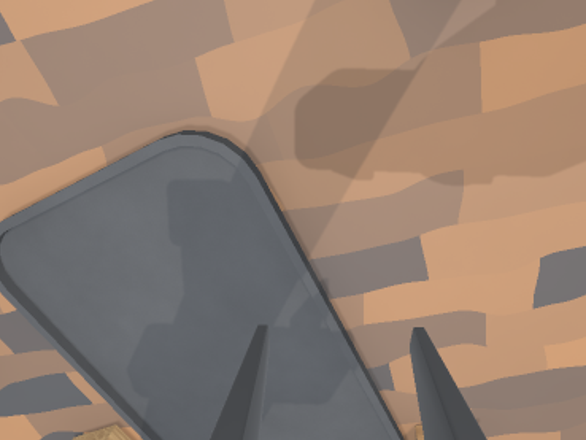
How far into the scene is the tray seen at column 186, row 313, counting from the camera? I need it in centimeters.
26.9 centimeters
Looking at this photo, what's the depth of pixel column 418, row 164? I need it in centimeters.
21.5 centimeters
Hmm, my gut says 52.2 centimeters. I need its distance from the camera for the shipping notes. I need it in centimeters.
21.5 centimeters
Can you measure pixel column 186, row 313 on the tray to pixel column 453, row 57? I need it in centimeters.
21.5 centimeters
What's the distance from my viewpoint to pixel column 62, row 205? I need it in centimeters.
24.5 centimeters
